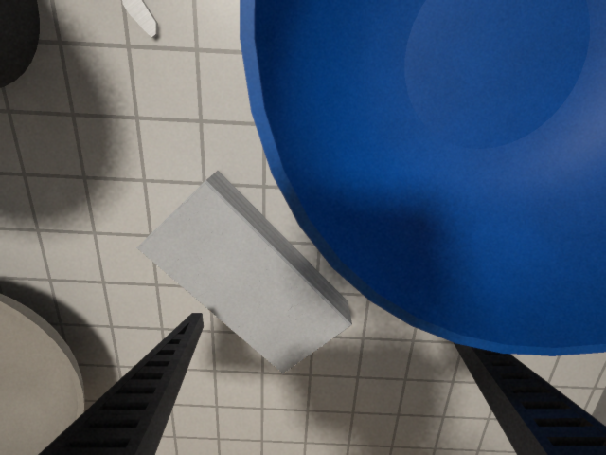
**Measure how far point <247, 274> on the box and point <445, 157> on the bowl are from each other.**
approx 9.2 cm

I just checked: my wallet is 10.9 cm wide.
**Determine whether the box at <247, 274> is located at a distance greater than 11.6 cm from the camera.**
yes

